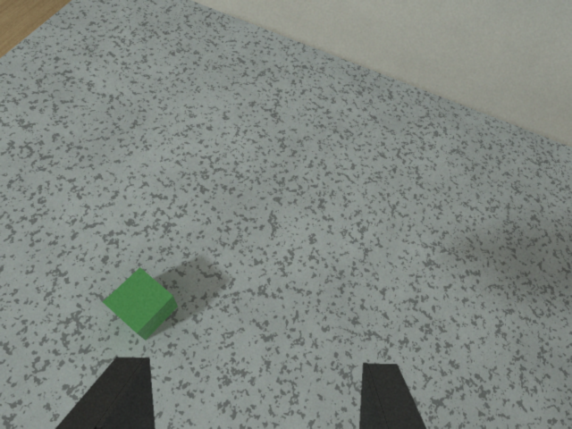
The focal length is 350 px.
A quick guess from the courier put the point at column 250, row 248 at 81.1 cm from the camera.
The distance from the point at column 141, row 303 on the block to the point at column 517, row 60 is 59.1 cm.
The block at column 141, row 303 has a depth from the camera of 22.2 cm.
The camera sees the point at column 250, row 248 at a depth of 28.4 cm.
